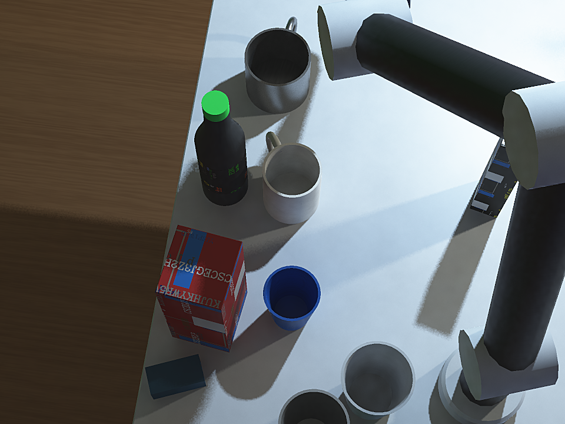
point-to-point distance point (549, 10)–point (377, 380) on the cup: 23.1 in
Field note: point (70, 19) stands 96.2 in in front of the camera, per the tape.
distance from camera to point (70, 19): 96.2 in
